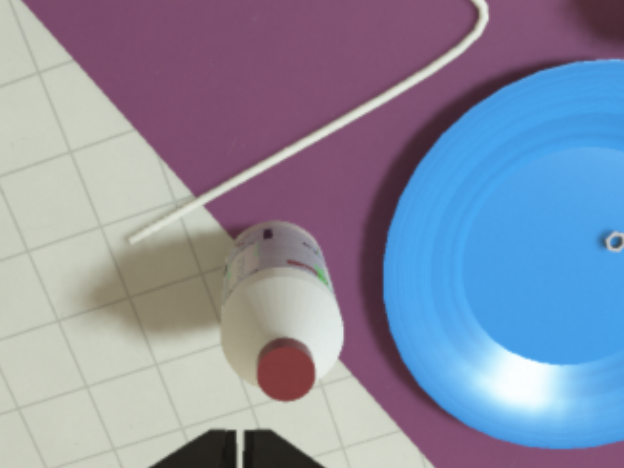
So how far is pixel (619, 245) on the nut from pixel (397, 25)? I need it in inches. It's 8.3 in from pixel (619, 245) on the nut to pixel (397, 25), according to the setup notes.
I get 8.3 in.
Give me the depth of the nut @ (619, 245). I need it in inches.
25.1 in.
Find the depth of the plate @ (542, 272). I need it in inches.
The depth is 25.3 in.
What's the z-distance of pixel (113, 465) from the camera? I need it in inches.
26.1 in.
